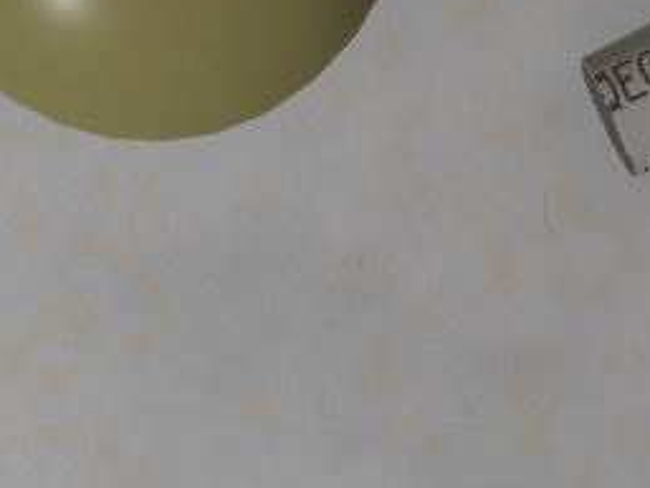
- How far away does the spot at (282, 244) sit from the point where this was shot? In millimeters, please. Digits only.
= 214
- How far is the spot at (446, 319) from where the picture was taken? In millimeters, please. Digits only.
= 221
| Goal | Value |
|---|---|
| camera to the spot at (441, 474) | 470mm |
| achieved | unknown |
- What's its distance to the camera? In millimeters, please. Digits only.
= 236
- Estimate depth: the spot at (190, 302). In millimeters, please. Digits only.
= 218
